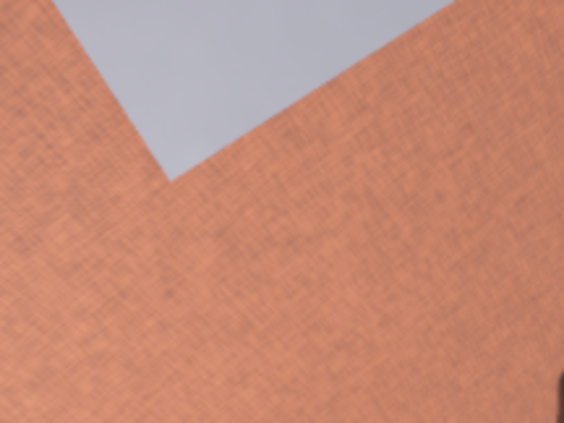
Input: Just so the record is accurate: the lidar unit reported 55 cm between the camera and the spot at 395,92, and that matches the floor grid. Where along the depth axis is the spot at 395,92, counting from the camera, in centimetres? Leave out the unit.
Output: 55
